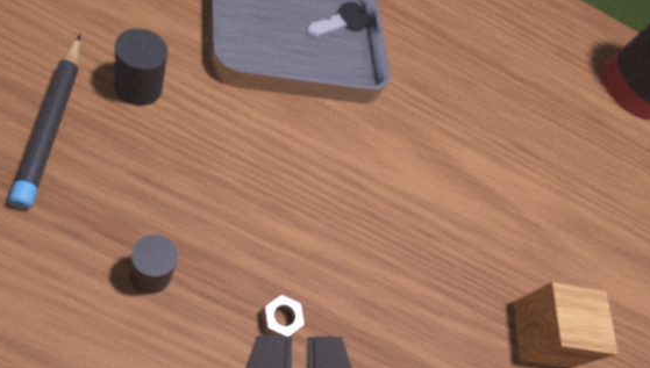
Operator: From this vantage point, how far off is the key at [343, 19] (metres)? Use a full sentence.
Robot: Along the camera's viewing axis, the key at [343, 19] is 0.367 m out.
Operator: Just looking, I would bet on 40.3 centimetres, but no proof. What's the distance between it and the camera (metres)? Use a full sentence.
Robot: The camera is separated from the key at [343, 19] by 0.367 m.
